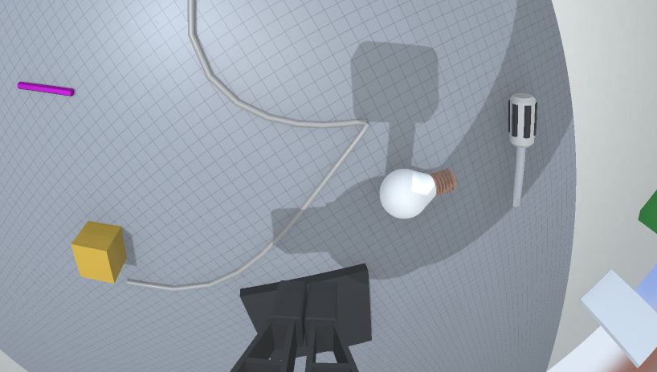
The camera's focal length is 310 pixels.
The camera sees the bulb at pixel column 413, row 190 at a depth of 19.1 cm.
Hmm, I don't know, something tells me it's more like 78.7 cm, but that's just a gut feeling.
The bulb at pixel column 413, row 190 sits 19.1 cm from the camera.
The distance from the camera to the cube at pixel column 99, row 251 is 16.7 cm.
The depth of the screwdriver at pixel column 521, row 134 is 20.5 cm.
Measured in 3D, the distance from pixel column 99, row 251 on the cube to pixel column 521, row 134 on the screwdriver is 32.1 cm.
